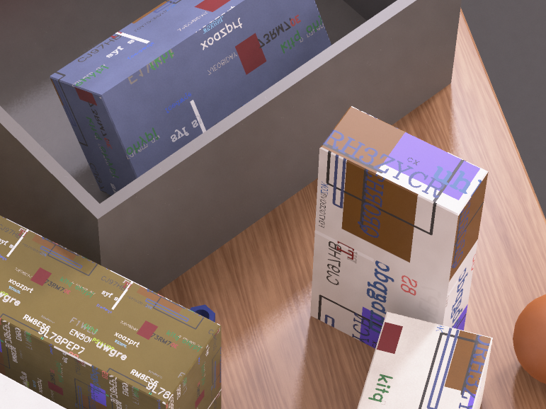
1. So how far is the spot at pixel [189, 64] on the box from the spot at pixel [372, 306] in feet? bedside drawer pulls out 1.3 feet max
0.6 feet or so.
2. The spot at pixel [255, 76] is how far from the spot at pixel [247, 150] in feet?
Roughly 0.2 feet.
